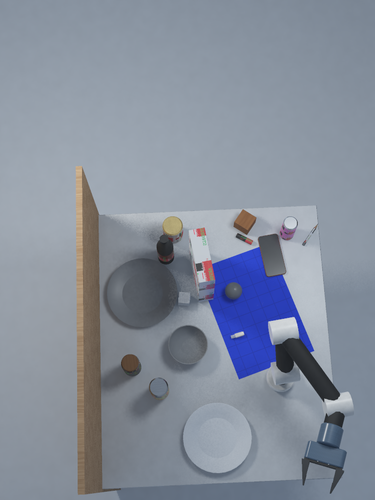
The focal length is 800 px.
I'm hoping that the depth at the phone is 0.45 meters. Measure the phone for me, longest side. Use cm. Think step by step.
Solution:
Depth ≈ 296.4 cm
Opposite edges: (267, 235), (276, 275)
Apparent span = √((276 - 267)² + (275 - 235)²) = 41 px
Actual span = depth × apparent span / focal length = 296.4 × 41 / 800 = 15.2 cm
